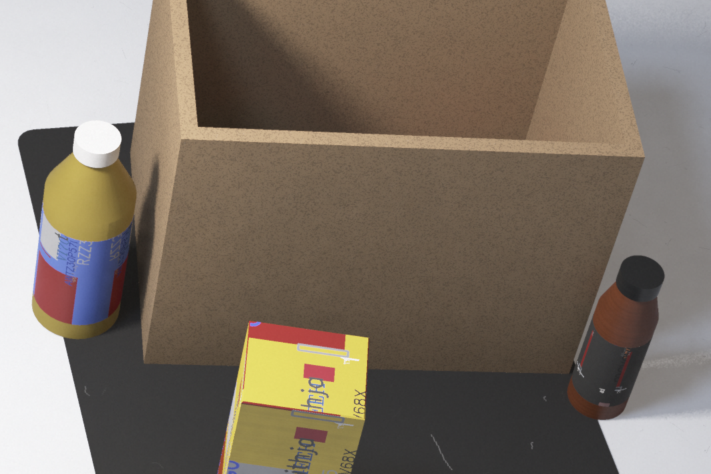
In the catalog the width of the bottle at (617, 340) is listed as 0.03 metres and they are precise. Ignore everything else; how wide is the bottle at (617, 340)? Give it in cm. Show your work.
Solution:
Actual size = 3.0 cm (your figure)
There's nothing to calculate: the width is 3.0 cm.
